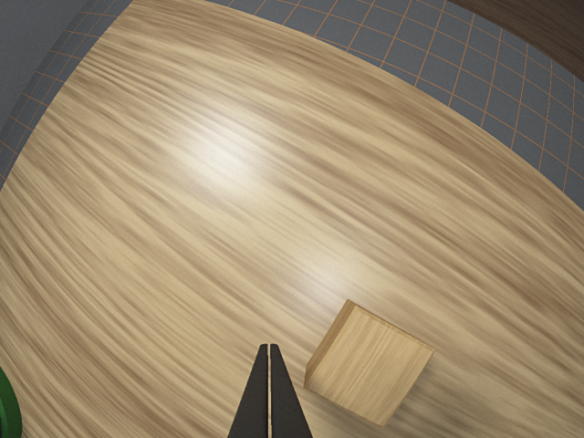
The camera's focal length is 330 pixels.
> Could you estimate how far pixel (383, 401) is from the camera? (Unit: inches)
4.7 inches
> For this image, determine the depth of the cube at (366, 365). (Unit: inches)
4.9 inches
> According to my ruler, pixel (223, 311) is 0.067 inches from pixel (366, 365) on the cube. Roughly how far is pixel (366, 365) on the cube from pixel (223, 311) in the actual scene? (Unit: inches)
It looks closer to 3.3 inches, so I'd double-check that 0.067 inches.
